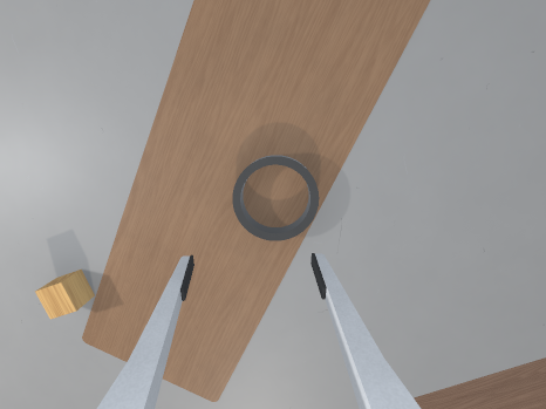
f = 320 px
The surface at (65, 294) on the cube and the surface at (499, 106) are 52.4 centimeters apart.
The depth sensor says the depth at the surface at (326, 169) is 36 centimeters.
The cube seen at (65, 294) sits 35.6 centimeters from the camera.
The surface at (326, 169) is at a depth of 36 centimeters.
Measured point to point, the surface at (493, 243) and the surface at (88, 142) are 47.2 centimeters apart.
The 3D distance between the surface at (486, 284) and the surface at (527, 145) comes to 15.2 centimeters.
